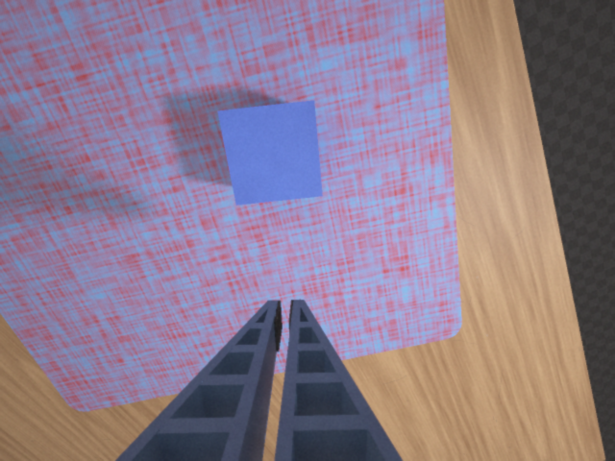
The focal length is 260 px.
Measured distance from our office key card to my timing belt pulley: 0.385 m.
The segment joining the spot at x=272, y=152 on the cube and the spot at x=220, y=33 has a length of 0.094 m.
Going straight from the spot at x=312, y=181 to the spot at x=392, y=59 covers 0.104 m.
